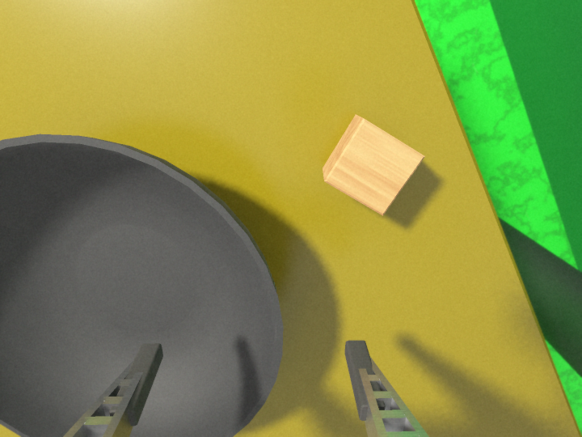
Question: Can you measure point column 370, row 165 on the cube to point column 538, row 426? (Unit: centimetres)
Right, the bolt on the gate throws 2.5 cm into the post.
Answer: Around 21.4 cm.

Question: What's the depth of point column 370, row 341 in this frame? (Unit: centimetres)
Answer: Around 21.6 cm.

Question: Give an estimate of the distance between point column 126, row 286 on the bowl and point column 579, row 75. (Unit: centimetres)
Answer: Around 69.3 cm.

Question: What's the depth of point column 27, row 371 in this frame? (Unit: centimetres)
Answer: Around 20.4 cm.

